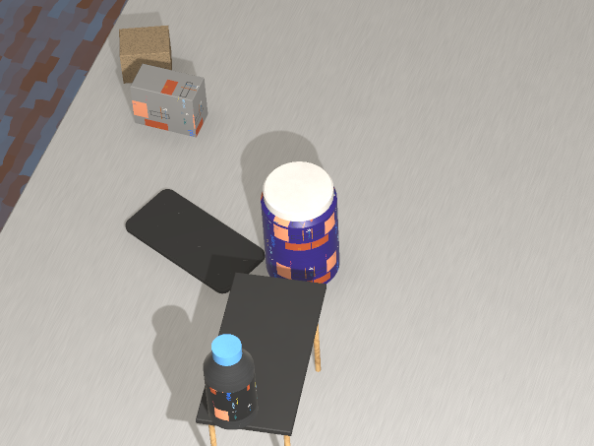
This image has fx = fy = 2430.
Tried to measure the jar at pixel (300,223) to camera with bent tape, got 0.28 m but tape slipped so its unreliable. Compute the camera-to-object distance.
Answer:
2.66 m
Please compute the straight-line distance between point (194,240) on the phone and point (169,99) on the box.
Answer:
0.19 m
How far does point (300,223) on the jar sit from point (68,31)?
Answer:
1.4 m
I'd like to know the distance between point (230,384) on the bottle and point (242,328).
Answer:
0.15 m
